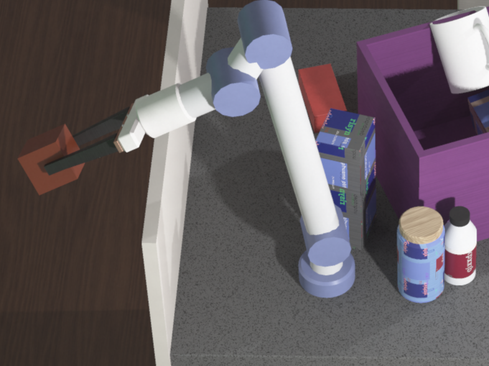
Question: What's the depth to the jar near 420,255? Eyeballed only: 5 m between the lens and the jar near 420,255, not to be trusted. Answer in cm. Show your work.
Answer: True size ≈ 6.8 cm
Opposite edges: (397, 254), (444, 254)
Size in the image = 444 - 397 = 47 px
Focal length ≈ 2470 px
Depth = focal length · true size / size in the image = 2470 · 6.8 / 47 = 357.4 cm
